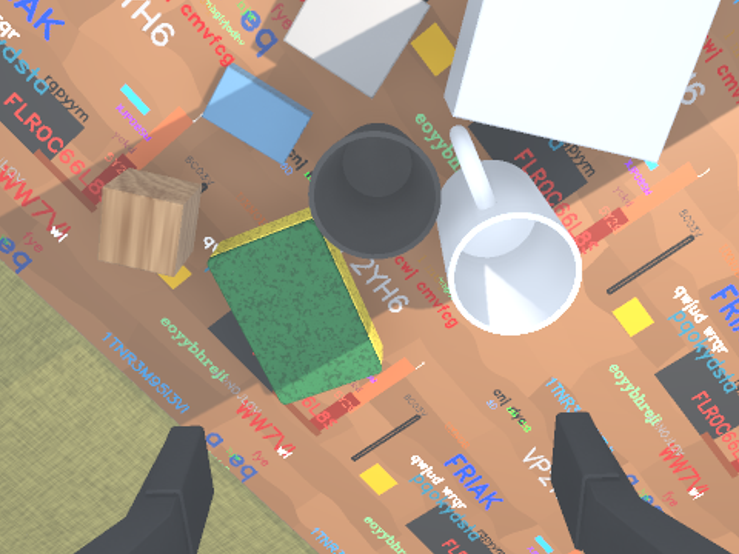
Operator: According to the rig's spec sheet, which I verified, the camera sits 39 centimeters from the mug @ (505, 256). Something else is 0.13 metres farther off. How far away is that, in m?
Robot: 0.52 metres
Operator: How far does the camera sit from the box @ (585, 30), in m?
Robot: about 0.294 metres
